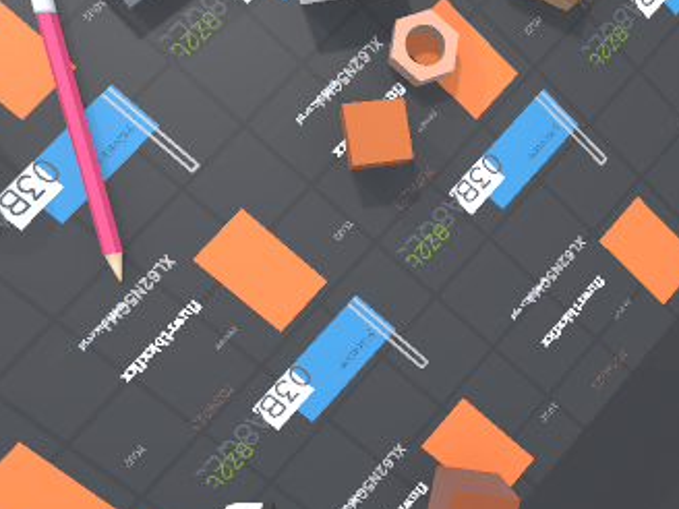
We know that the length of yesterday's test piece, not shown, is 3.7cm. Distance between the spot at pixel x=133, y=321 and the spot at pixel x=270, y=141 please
11.2cm.

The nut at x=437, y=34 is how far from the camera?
42.7cm.

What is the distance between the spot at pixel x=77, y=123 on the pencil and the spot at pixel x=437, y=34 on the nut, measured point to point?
17.7cm.

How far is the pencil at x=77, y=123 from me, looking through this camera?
42.5cm.

